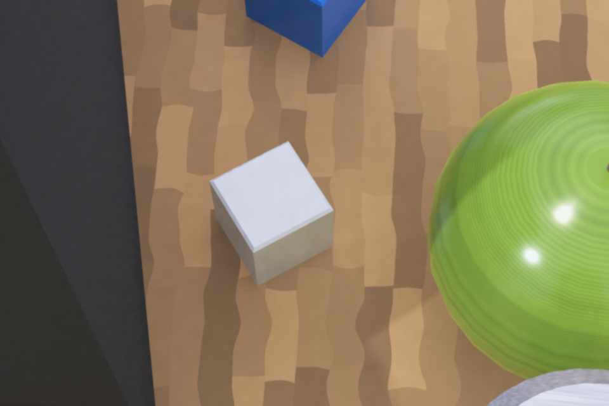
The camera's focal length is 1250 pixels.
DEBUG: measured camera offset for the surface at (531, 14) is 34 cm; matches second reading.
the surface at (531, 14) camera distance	34 cm
